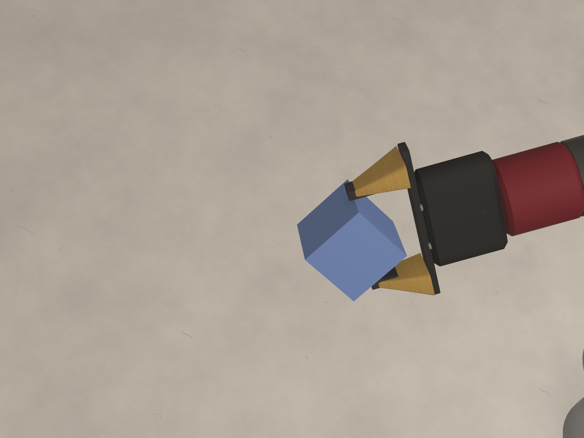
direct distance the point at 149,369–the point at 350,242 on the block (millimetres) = 222
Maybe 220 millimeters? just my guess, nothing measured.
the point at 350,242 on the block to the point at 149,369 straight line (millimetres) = 222
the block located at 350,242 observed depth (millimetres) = 719
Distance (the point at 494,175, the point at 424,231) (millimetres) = 66
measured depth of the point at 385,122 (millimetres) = 978
